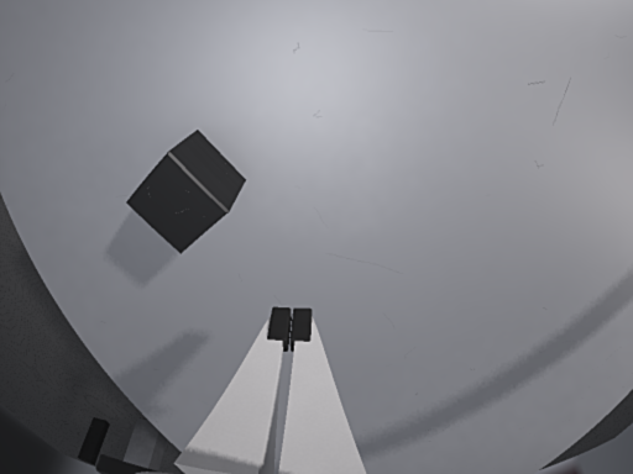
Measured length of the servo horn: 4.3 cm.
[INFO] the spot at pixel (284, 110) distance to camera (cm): 12.4
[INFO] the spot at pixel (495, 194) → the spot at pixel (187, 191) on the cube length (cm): 13.7
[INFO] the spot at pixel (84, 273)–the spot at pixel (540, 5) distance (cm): 29
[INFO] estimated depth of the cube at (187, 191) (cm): 11
